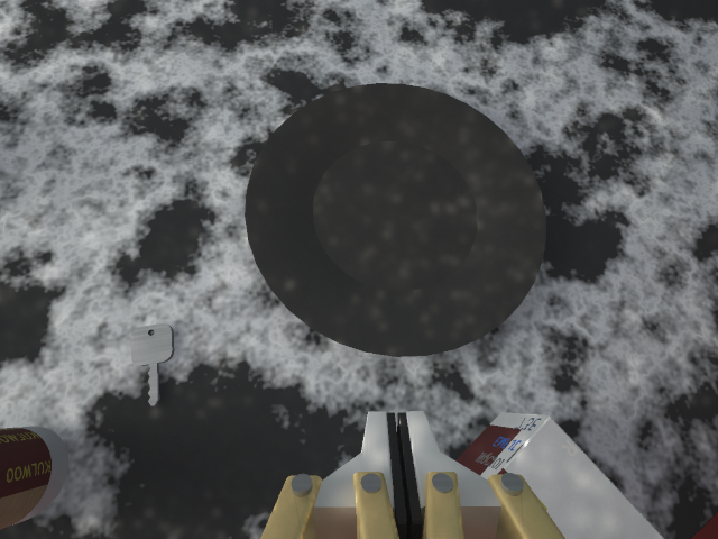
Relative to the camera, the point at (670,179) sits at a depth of 32.6 centimeters.
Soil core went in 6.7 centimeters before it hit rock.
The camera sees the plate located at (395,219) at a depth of 29.3 centimeters.
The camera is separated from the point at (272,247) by 26.8 centimeters.
